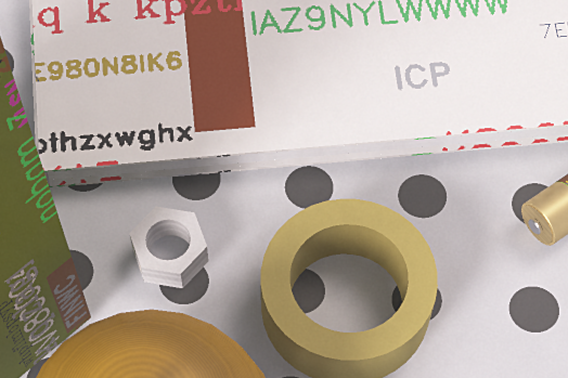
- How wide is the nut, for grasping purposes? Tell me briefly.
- Edge to edge, the nut spans 1.9 centimeters.
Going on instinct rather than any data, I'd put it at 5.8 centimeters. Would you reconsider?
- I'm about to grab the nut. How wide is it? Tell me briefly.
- In reality, the nut is 1.9 centimeters wide.
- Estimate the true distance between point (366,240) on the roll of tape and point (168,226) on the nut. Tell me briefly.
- Straight-line distance, point (366,240) on the roll of tape to point (168,226) on the nut: 5.7 centimeters.
